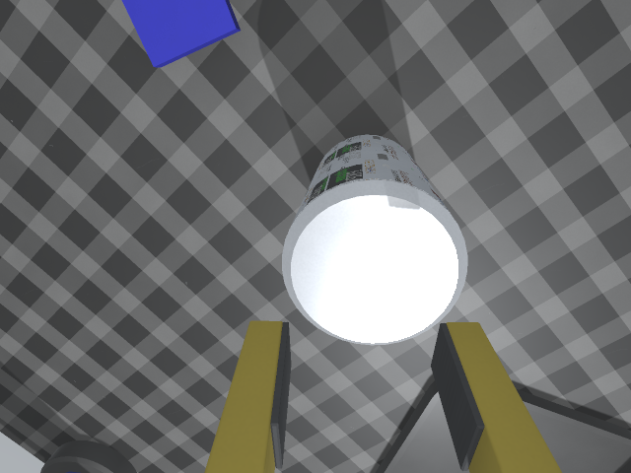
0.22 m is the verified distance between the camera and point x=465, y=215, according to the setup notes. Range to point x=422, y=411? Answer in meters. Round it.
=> 0.27 m.
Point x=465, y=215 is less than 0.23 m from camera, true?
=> yes
